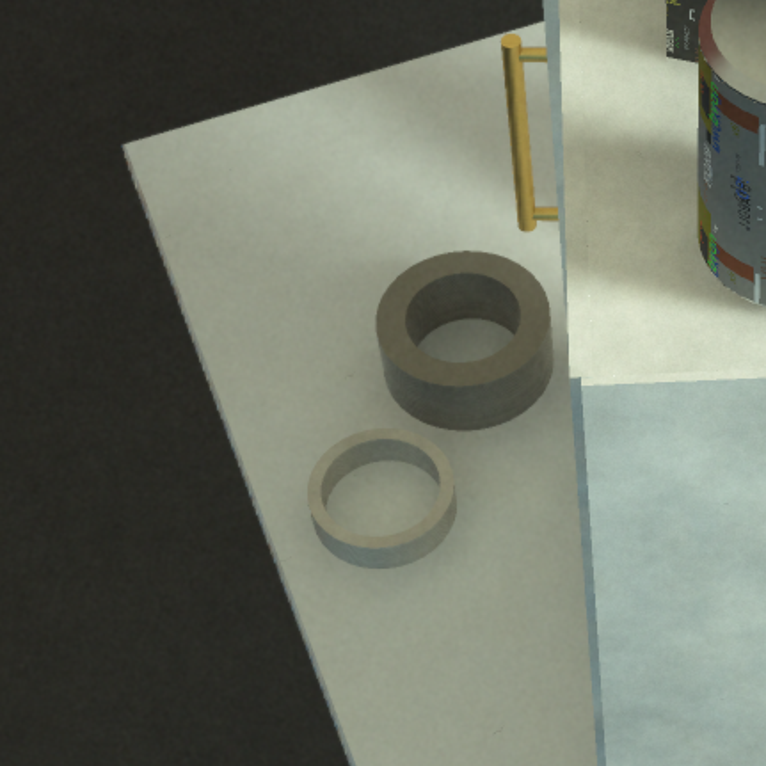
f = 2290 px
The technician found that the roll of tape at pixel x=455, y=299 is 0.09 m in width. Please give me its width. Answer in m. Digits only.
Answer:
0.09
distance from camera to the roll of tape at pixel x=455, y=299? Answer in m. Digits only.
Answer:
1.26
